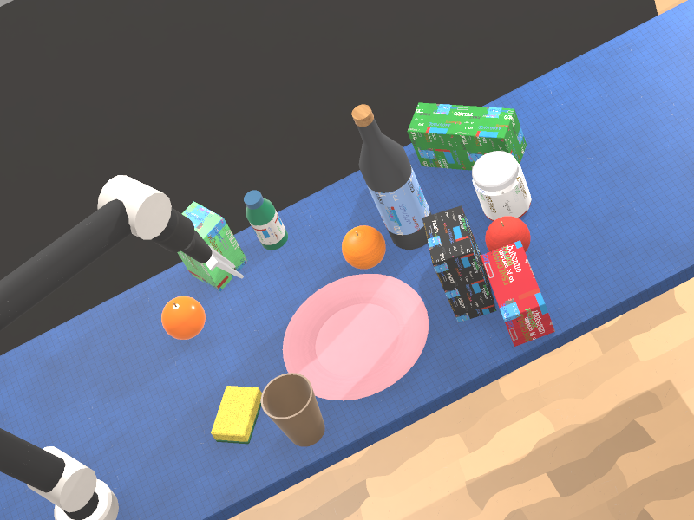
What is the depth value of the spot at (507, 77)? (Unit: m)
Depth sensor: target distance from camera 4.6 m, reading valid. 4.6 m
